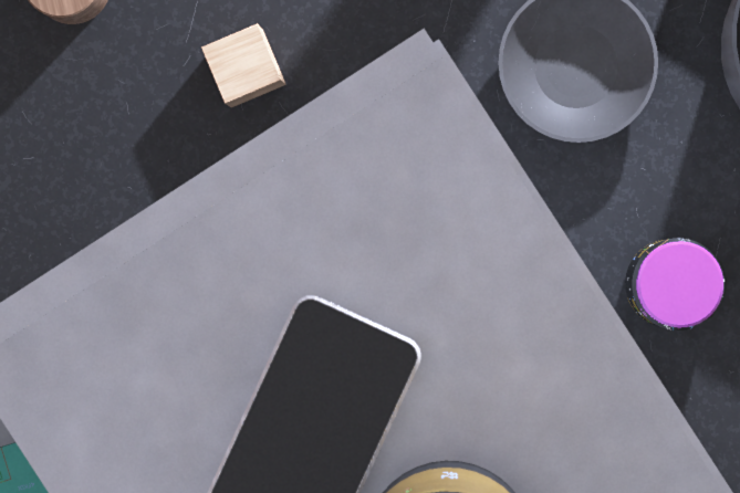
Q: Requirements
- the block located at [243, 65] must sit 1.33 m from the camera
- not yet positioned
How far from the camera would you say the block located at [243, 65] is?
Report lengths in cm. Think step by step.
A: Real span ≈ 4.6 cm
Opposite edges: (215, 78), (272, 53)
Span in the image = √((272 - 215)² + (78 - 53)²) = 62 px
Focal length ≈ 2210 px
Depth = focal length · real span / span in the image = 2210 · 4.6 / 62 = 164.0 cm
